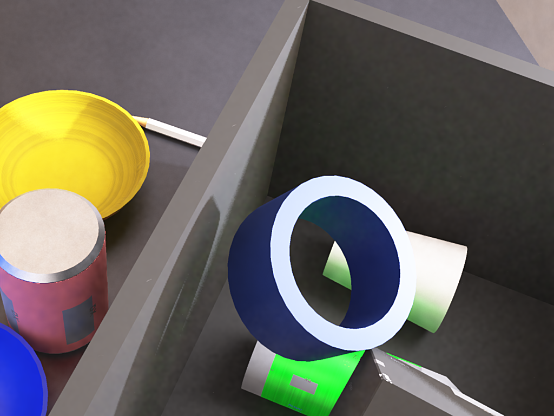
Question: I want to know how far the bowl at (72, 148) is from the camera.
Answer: Roughly 731 mm

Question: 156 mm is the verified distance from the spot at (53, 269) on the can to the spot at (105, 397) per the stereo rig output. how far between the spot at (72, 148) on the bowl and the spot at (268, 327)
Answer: Roughly 332 mm

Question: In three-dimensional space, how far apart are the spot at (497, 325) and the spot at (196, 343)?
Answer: Roughly 242 mm

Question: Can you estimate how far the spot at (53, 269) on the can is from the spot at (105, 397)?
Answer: 156 mm

